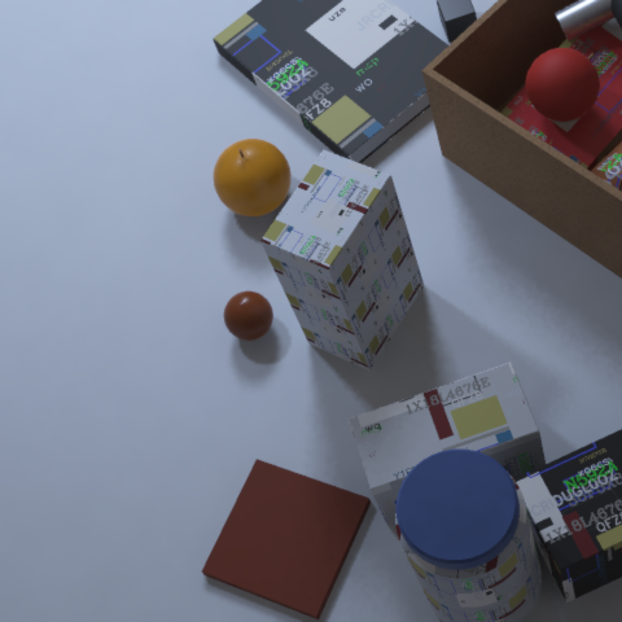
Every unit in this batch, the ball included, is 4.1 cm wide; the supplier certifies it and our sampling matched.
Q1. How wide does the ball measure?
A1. 4.1 cm

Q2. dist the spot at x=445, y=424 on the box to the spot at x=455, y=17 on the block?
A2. roughly 44.7 cm

